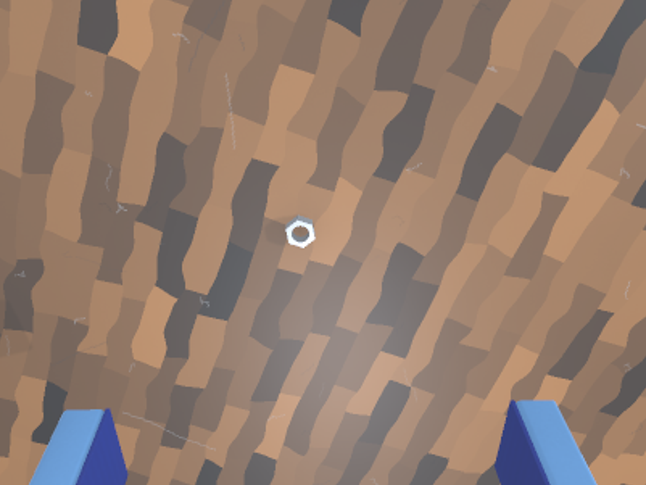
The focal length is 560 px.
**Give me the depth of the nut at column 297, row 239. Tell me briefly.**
Approximately 204 mm.

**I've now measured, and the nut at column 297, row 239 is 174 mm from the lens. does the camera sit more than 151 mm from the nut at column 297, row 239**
Yes.

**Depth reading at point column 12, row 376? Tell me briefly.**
198 mm from the camera.

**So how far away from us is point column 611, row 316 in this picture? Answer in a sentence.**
It's 191 mm away.

